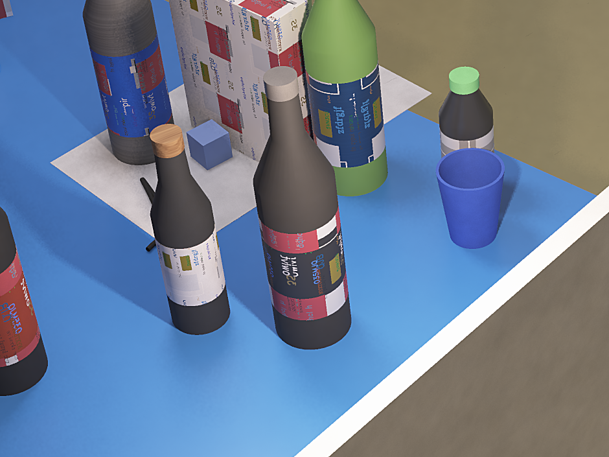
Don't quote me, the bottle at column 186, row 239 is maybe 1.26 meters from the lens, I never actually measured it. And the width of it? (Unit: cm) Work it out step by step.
Distance from the camera ~ 157.9 cm
Endpoints: (154, 235), (215, 223)
Size in pixels = sqrt((215 - 154)**2 + (235 - 223)**2) = 62 px
Focal length ~ 1650 px
Actual size = distance from the camera * size in pixels / focal length = 157.9 * 62 / 1650 = 5.9 cm
